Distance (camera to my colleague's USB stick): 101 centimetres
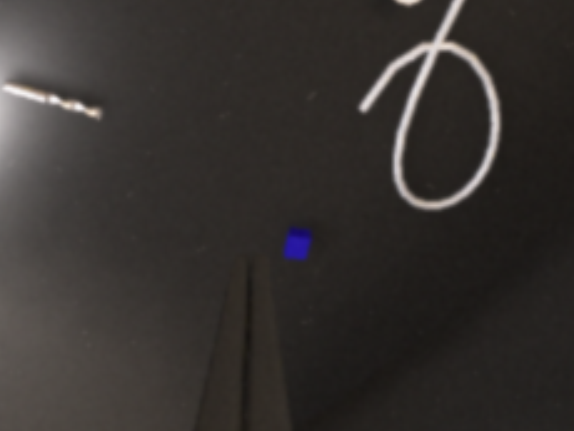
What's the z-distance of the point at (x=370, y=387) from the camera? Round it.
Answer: ~98 centimetres
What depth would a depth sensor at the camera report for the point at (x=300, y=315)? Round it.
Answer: ~63 centimetres
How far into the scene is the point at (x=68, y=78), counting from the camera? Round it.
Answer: ~43 centimetres
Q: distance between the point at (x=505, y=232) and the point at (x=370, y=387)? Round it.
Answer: ~53 centimetres
